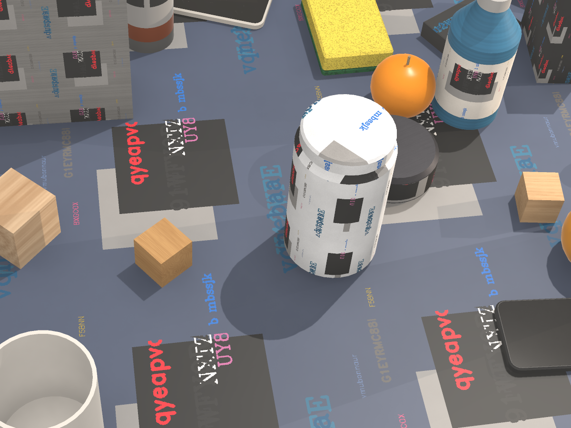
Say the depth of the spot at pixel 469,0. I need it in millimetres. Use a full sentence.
The spot at pixel 469,0 sits 1160mm from the camera.
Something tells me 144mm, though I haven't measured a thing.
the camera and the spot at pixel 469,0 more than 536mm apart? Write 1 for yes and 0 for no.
1
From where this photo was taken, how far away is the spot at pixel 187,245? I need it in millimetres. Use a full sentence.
The spot at pixel 187,245 has a depth from the camera of 922mm.
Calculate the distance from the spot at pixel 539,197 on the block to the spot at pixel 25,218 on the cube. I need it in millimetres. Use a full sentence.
In the real scene, the spot at pixel 539,197 on the block and the spot at pixel 25,218 on the cube are separated by 446mm, point to point.
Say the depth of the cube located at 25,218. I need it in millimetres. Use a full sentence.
The z-distance from the camera to the cube located at 25,218 is 907mm.
